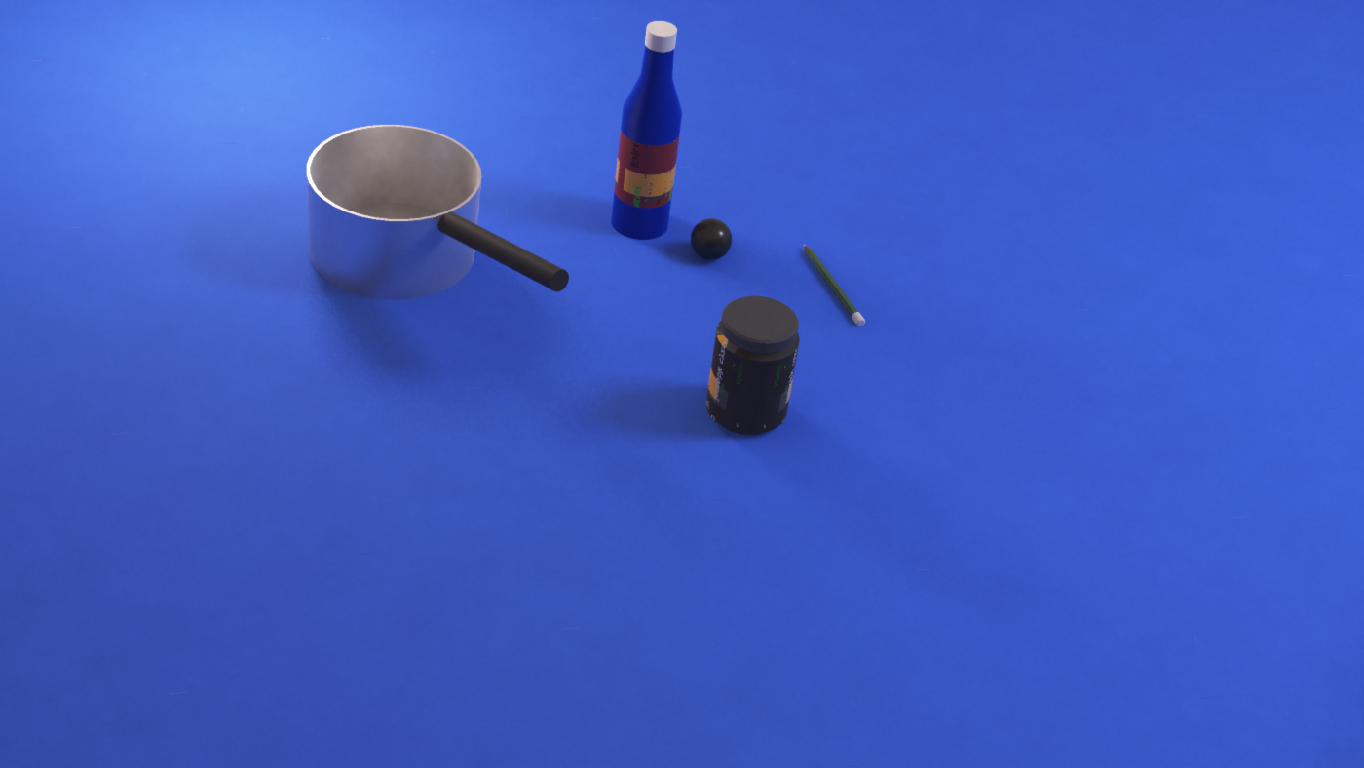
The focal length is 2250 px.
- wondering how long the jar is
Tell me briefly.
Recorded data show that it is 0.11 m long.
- It's 0.11 m long.
